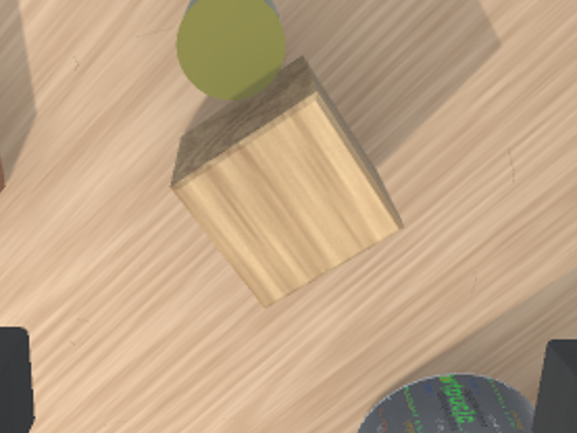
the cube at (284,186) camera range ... 19.1cm
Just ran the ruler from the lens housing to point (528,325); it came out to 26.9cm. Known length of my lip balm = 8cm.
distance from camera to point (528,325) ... 26.9cm
